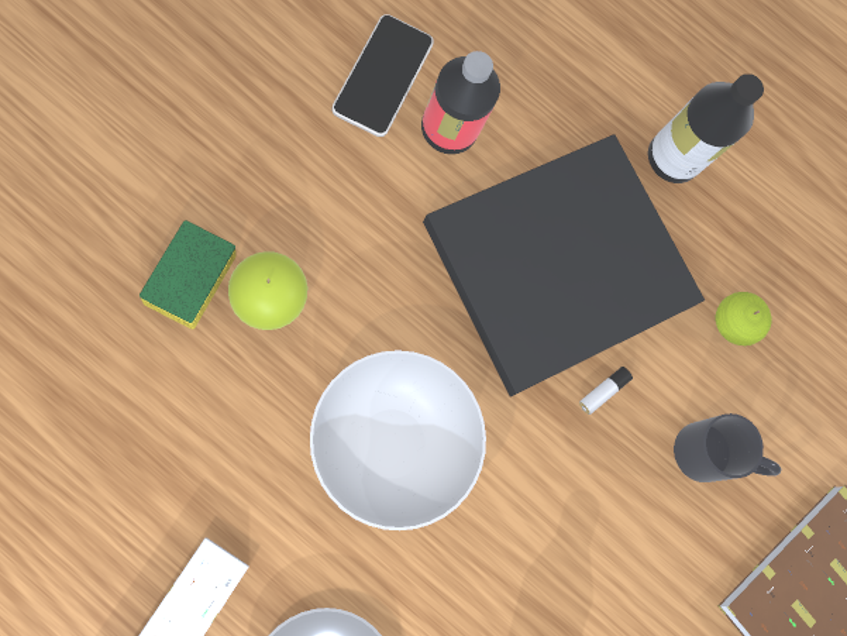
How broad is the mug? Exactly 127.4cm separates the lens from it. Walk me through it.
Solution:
Distance from the camera ≈ 127.4 cm, as given
Edges: (674, 452), (761, 443)
Apparent span = √((761 − 674)² + (452 − 443)²) = 87 px
Focal length ≈ 1030 px
Physical span = distance from the camera × apparent span ÷ focal length = 127.4 × 87 ÷ 1030 = 10.8 cm
